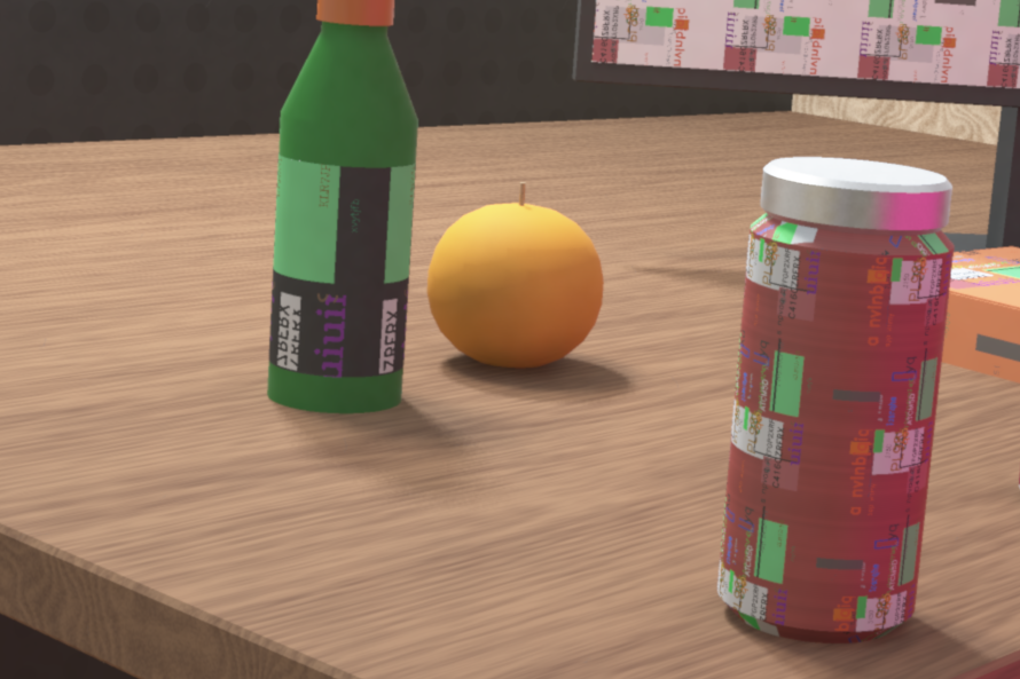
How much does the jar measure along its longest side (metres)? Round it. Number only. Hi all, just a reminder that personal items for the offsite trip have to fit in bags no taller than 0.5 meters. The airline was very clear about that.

0.14

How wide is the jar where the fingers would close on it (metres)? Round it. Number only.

0.06

